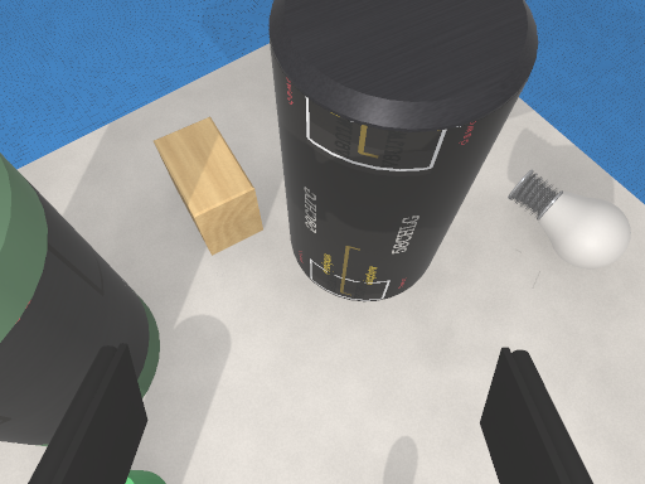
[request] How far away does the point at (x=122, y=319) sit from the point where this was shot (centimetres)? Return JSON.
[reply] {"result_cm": 16.3}
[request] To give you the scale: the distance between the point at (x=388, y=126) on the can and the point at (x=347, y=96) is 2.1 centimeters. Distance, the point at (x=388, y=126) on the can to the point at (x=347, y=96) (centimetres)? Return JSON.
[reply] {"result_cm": 2.1}
